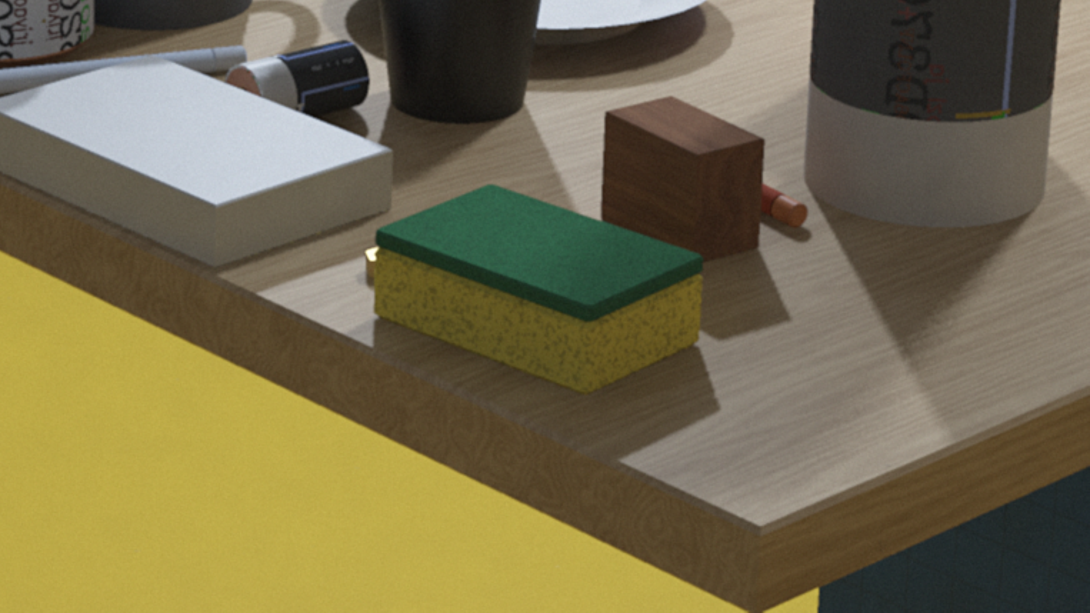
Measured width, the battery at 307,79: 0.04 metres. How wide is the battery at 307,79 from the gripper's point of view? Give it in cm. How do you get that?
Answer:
Real span ≈ 4.0 cm (your figure)
No estimate is needed, so the answer is 4.0 cm.
